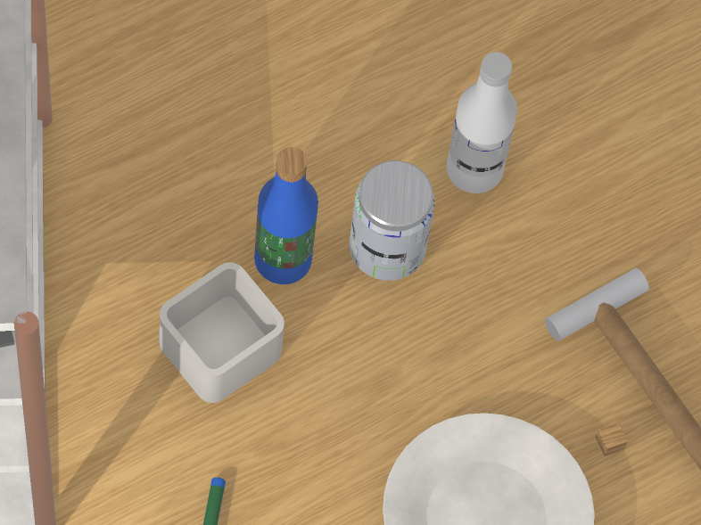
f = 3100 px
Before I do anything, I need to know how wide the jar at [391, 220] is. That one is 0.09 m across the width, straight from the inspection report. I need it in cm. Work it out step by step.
Actual size ≈ 9.0 cm (given)
So the width is 9.0 cm.
